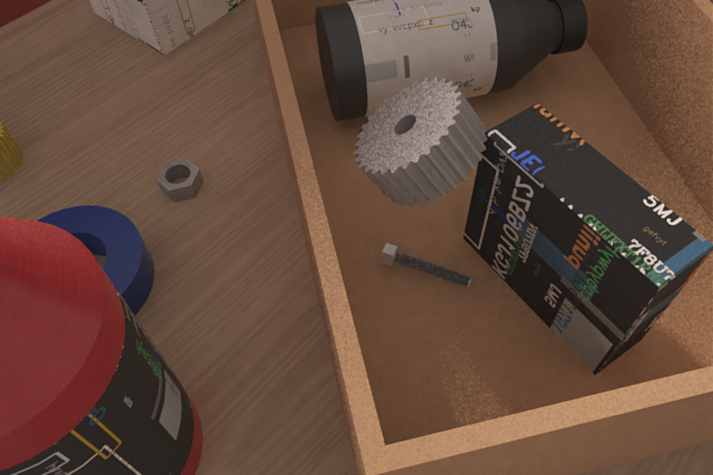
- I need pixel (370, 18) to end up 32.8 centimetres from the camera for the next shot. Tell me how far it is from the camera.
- I'd estimate 30.4 centimetres.
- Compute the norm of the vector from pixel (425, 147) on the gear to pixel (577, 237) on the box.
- Estimated: 6.3 centimetres.
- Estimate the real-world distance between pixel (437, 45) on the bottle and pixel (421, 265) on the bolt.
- Around 11 centimetres.
